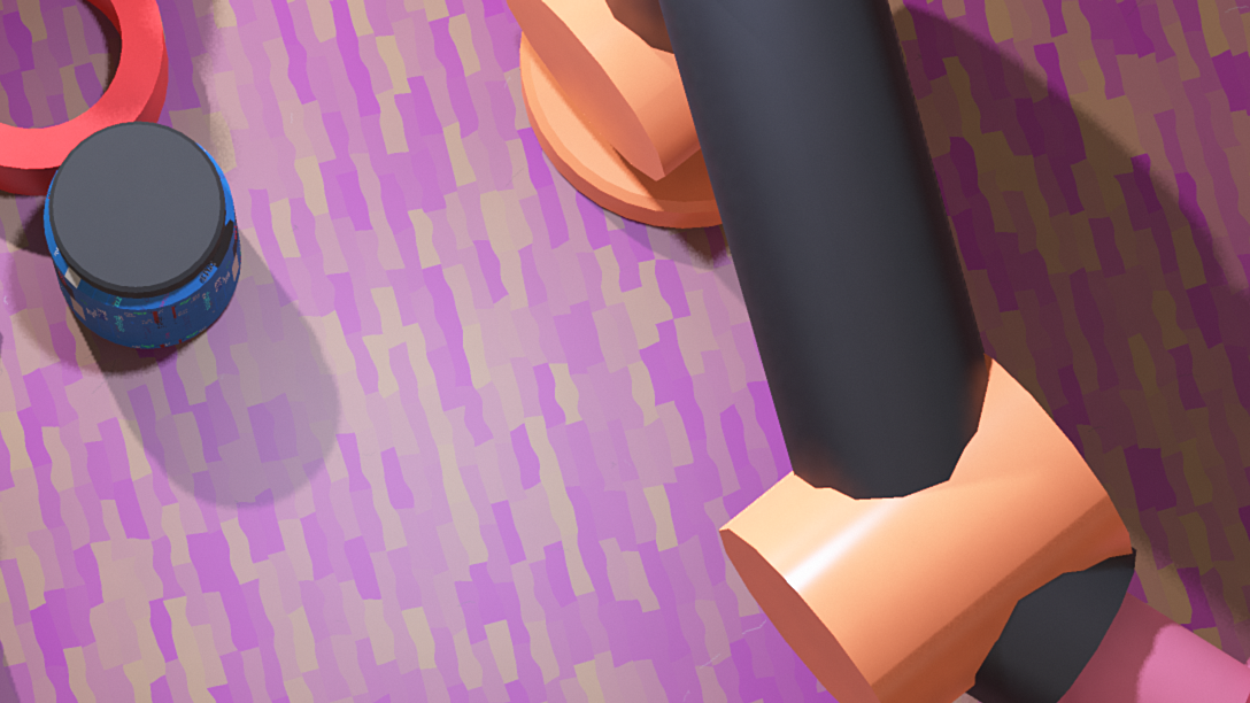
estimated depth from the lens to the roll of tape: 9.6 feet.
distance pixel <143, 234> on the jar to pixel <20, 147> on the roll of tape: 0.3 feet.
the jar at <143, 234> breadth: 0.3 feet.
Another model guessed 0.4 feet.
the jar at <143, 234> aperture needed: 0.3 feet.
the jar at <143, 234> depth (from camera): 9.4 feet.
